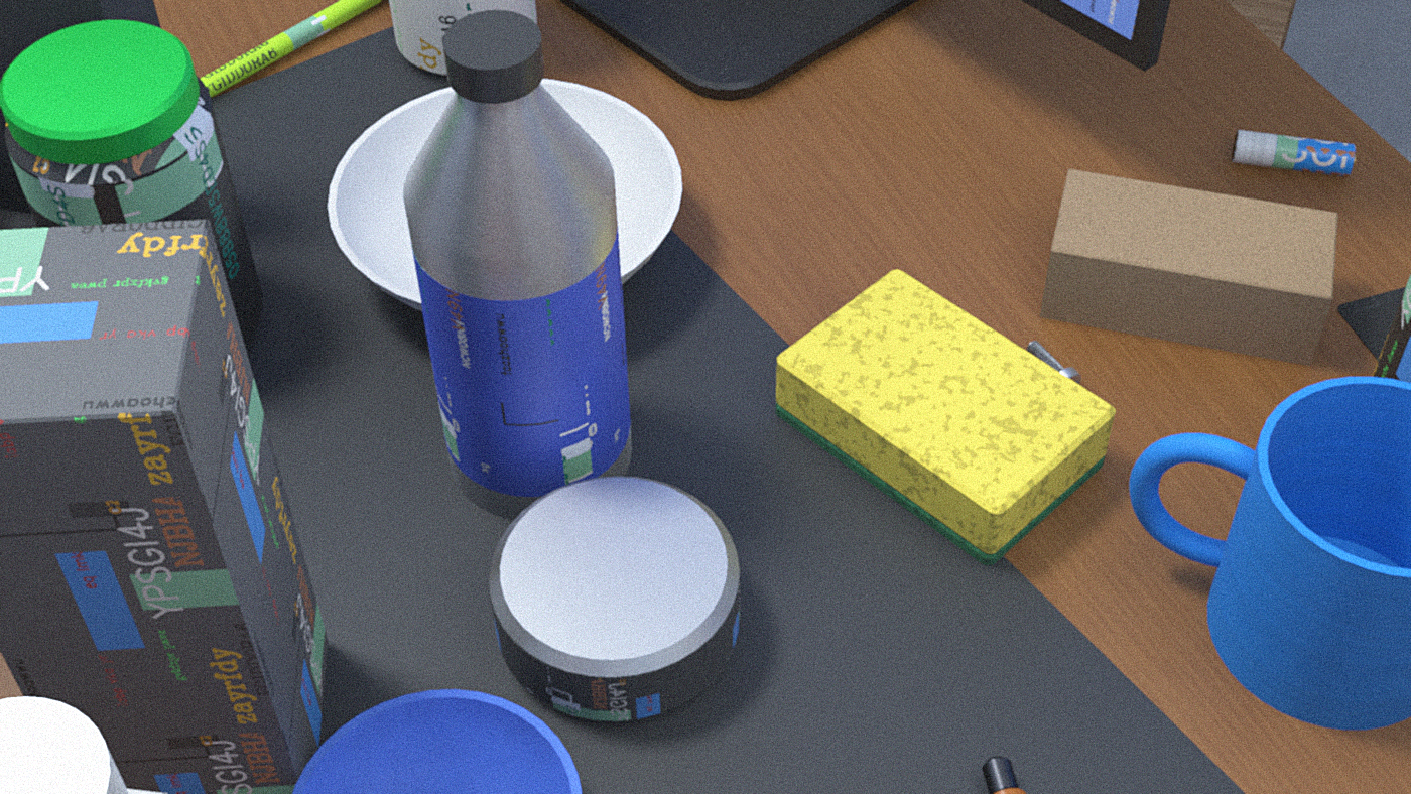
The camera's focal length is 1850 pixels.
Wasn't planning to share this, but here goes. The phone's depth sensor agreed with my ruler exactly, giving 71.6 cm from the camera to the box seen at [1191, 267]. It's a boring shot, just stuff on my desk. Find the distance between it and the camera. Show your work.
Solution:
Depth = 71.6 cm (your figure)
There's nothing to calculate: the depth is 71.6 cm.
